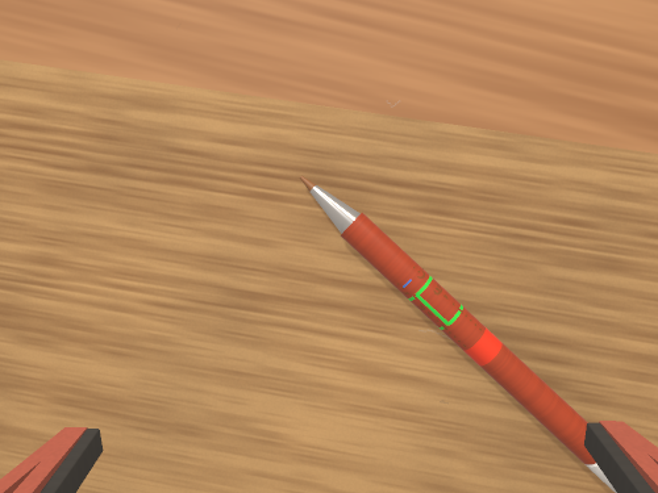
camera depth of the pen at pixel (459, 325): 15.4 centimeters
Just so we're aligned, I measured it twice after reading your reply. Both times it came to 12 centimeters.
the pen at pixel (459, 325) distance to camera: 12 centimeters
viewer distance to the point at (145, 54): 13 centimeters
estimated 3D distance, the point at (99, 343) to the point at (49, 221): 3.6 centimeters
